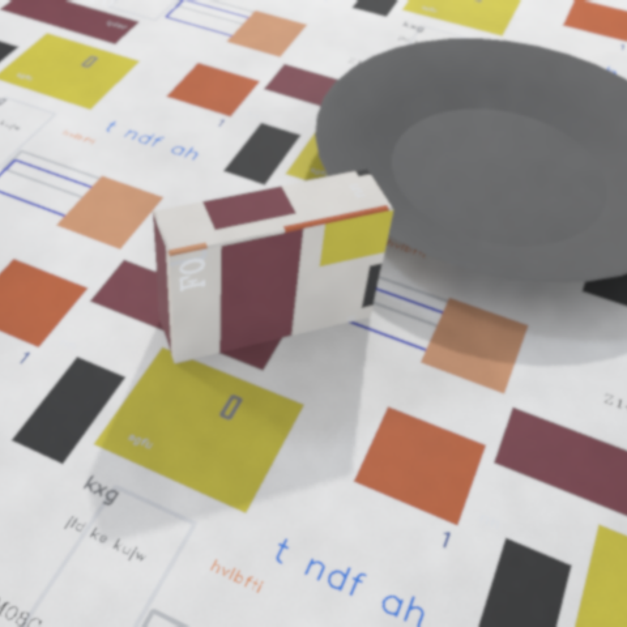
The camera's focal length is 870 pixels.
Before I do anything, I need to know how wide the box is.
It measures about 91 mm.
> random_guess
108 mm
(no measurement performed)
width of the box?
Approximately 91 mm.
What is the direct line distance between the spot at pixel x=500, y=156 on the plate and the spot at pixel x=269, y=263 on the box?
They're about 180 mm apart.
